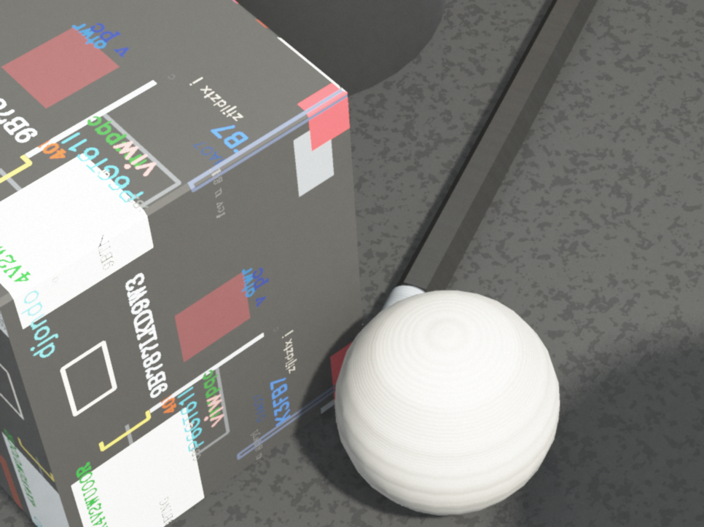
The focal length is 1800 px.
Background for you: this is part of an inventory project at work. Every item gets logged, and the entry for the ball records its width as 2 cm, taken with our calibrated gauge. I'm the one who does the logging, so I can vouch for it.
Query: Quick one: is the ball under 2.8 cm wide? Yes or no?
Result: yes
